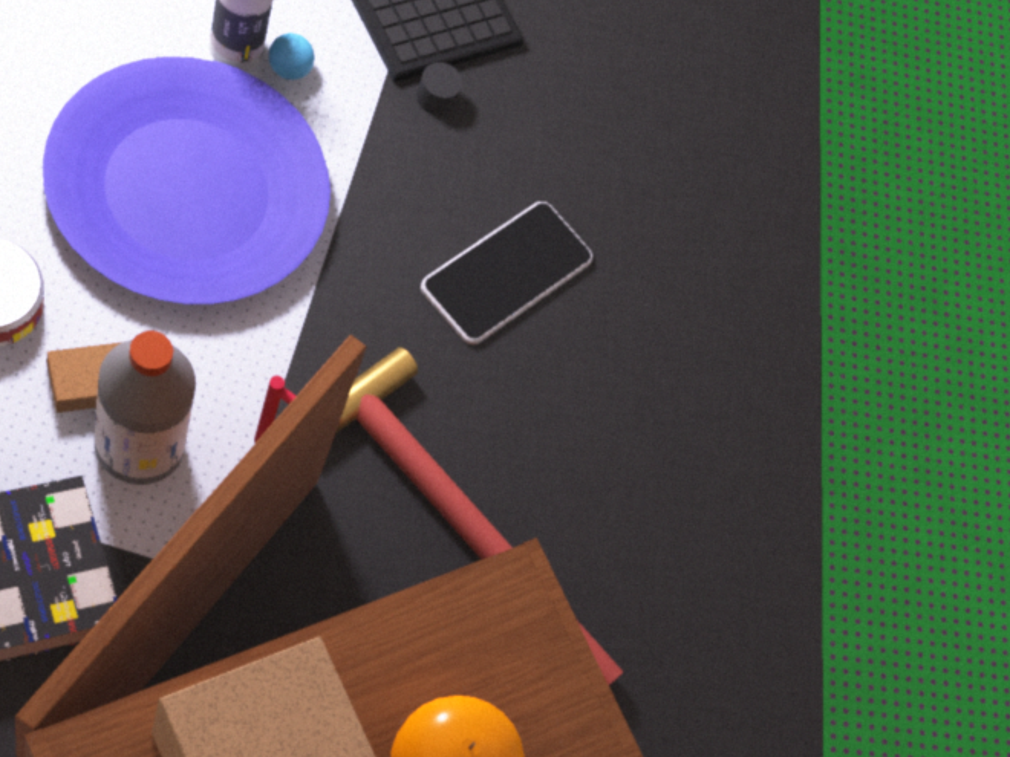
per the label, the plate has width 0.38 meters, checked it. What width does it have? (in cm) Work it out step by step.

True span = 38.0 cm (given)
So the width is 38.0 cm.
